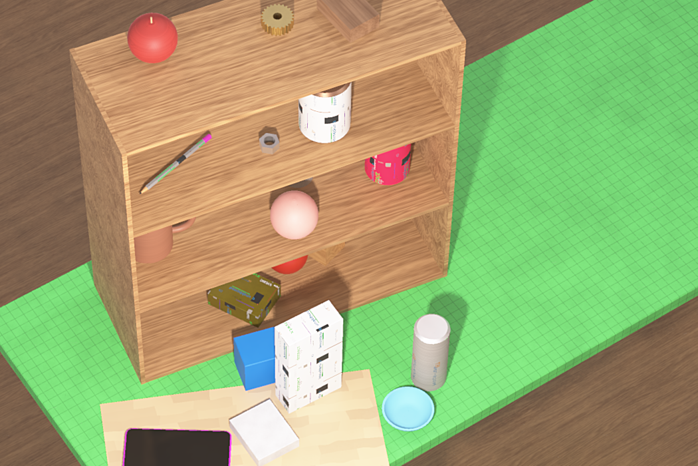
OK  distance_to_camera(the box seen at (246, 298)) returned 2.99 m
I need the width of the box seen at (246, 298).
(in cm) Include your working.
Depth = 299.0 cm, as given
Edge pixels: (222, 284), (272, 307)
Size in the image = √((272 − 222)² + (307 − 284)²) = 55 px
Focal length ≈ 2590 px
True size = depth × size in the image ÷ focal length = 299.0 × 55 ÷ 2590 = 6.3 cm
